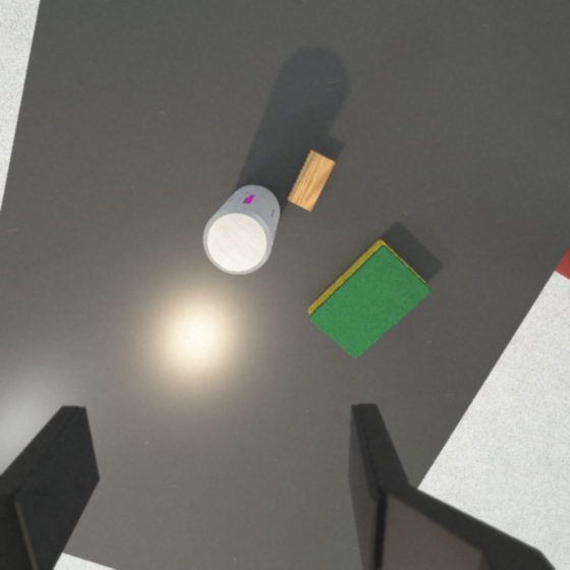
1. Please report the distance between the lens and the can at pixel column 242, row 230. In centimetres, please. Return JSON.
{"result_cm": 35}
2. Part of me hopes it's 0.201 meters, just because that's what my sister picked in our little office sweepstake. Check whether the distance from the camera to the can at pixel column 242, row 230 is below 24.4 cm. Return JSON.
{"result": false}
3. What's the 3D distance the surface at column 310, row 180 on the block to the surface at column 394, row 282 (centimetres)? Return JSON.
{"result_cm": 13.1}
